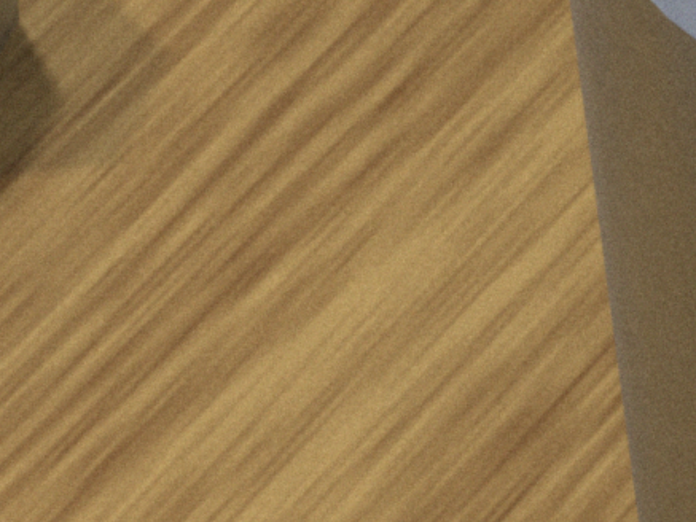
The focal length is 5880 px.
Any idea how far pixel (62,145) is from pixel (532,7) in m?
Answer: 0.051 meters
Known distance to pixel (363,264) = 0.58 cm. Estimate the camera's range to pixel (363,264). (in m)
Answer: That 0.58 cm doesn't fit this picture. I'd estimate 0.577 meters.
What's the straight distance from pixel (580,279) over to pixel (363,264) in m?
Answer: 0.021 meters
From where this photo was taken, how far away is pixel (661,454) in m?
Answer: 0.51 meters
